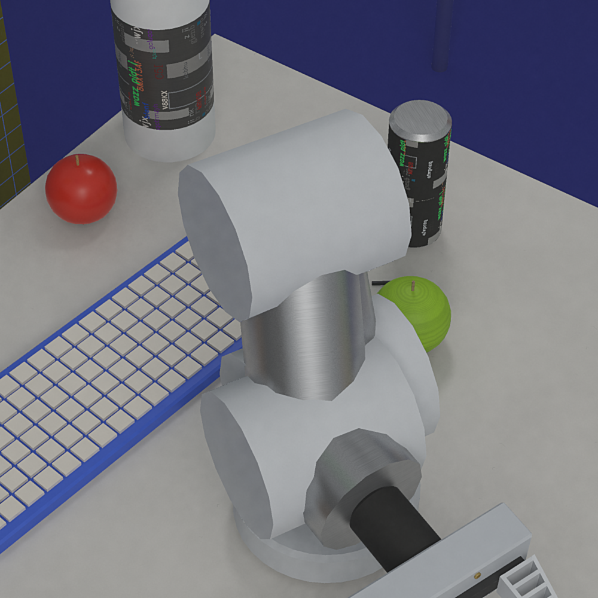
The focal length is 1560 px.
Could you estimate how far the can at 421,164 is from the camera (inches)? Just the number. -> 51.7
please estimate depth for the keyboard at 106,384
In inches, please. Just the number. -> 49.6
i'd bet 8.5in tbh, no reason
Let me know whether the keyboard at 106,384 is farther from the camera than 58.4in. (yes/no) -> No
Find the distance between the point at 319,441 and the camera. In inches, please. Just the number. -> 39.9
